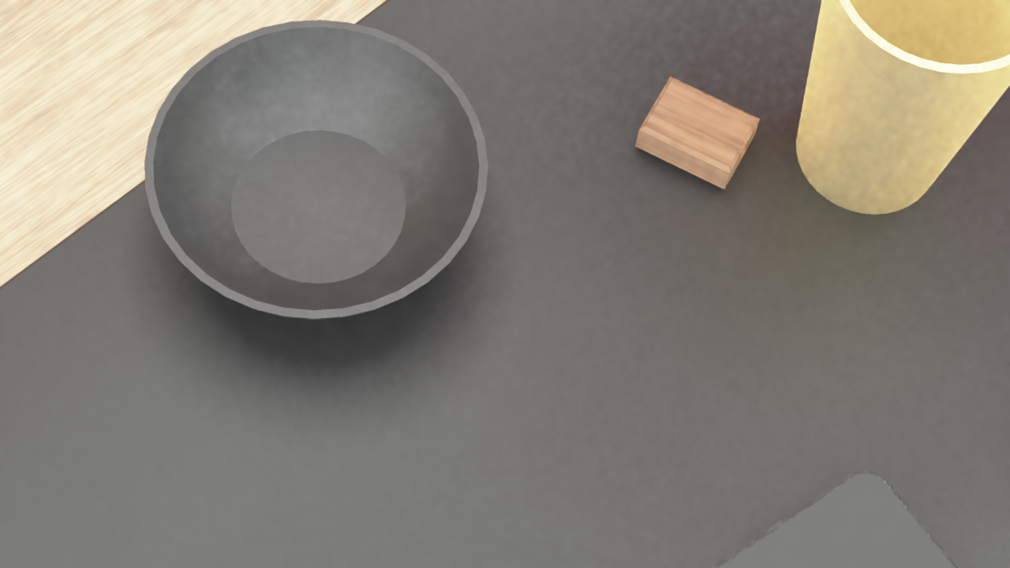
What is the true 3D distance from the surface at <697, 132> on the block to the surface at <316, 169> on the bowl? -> Roughly 13.8 cm.
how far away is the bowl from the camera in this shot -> Roughly 72.3 cm.
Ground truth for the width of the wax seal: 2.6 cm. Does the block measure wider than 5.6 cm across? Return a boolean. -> False
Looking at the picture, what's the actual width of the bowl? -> Roughly 11.6 cm.
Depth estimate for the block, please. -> Roughly 72.7 cm.
